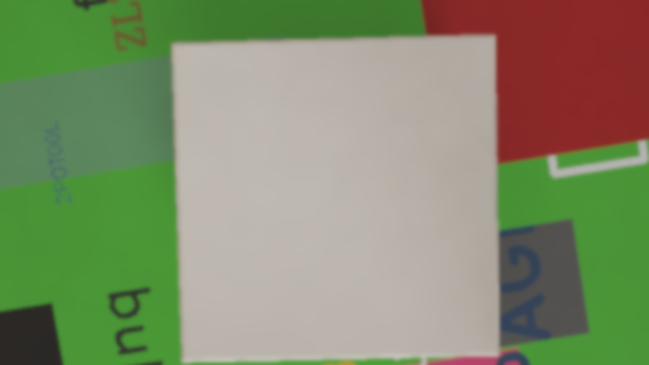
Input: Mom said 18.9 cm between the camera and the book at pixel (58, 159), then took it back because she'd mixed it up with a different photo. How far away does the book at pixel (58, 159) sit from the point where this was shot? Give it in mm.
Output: 170 mm.
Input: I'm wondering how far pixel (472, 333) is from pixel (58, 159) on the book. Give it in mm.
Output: 88 mm.
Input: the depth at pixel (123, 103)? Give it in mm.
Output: 169 mm.
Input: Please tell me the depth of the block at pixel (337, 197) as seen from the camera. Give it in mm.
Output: 124 mm.
